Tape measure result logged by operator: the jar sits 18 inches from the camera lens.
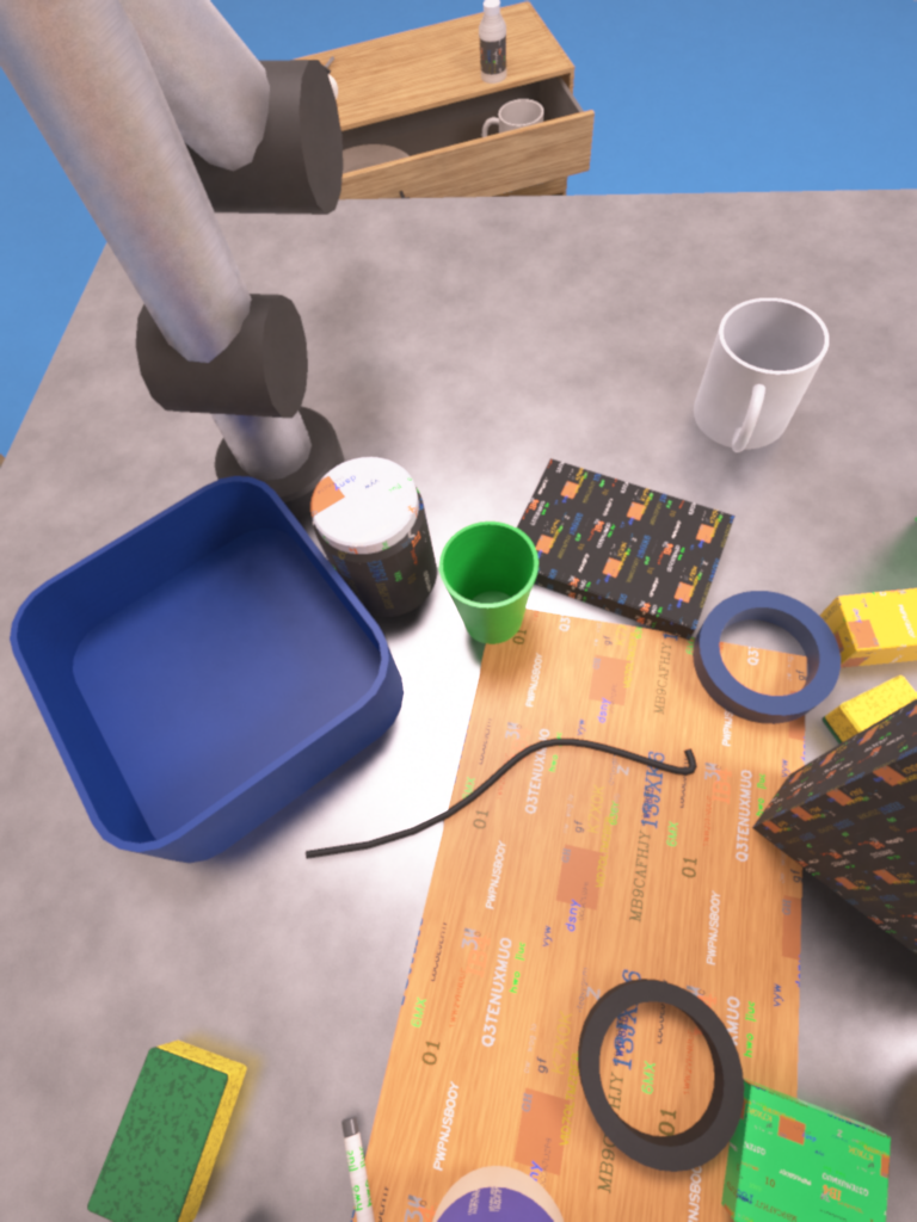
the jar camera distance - 18 inches
